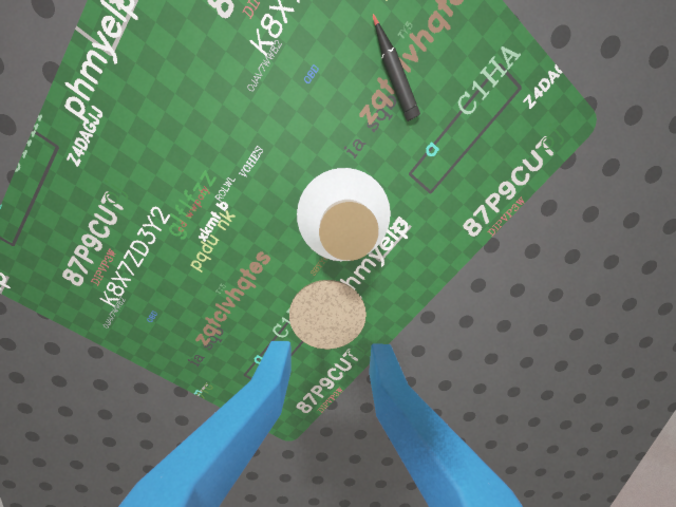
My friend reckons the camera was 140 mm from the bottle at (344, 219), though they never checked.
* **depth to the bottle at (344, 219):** 126 mm
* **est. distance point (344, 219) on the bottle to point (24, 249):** 375 mm
